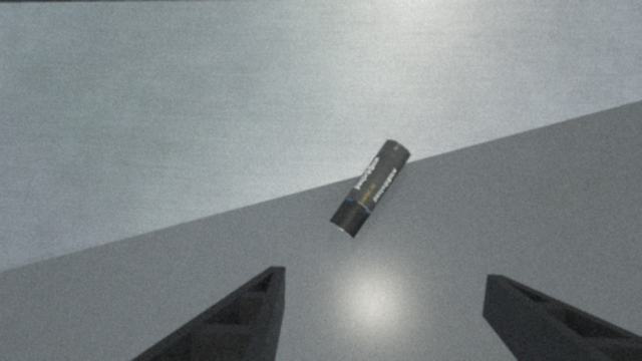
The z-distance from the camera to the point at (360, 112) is 18.8 cm.
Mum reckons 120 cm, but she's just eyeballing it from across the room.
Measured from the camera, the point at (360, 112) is 18.8 cm away.
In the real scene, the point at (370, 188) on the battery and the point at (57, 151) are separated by 18.4 cm, point to point.
